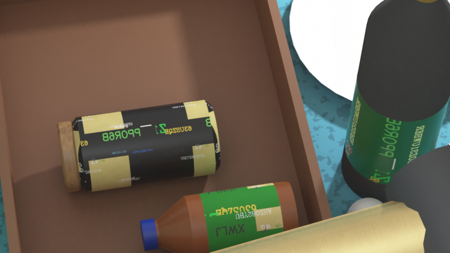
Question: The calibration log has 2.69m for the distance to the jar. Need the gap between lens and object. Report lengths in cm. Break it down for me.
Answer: Distance = 269.0 cm (your figure)
Answer: 269.0 cm
